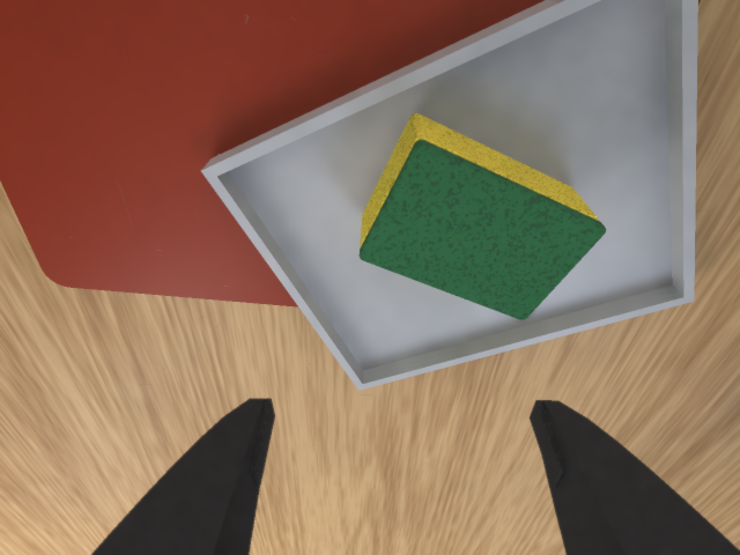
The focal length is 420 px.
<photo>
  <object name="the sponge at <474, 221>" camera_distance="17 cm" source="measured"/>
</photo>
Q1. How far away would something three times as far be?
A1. 51 cm

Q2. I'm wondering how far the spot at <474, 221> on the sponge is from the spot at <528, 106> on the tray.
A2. 6 cm

